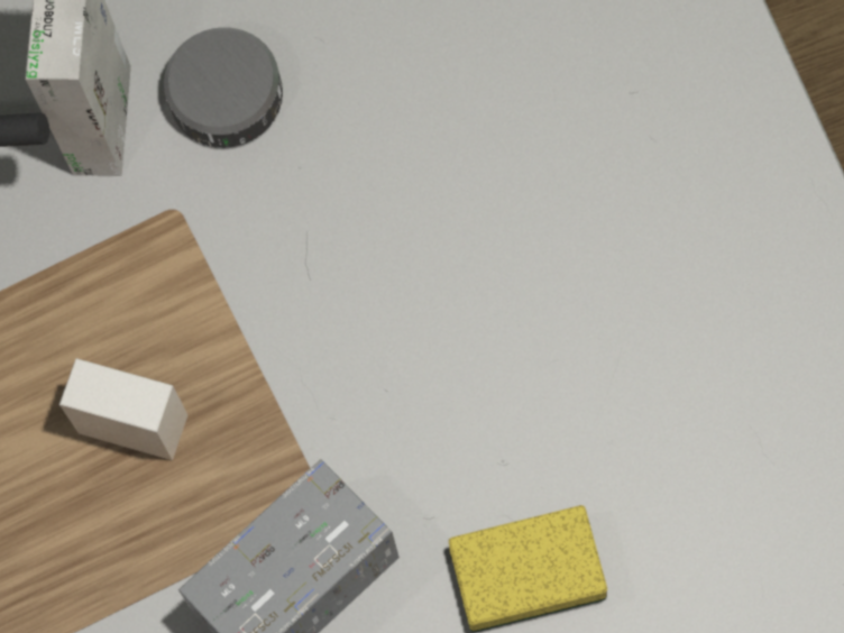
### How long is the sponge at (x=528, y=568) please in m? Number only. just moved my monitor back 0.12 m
0.1

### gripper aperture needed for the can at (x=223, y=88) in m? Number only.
0.08

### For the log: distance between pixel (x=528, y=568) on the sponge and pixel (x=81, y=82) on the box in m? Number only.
0.45

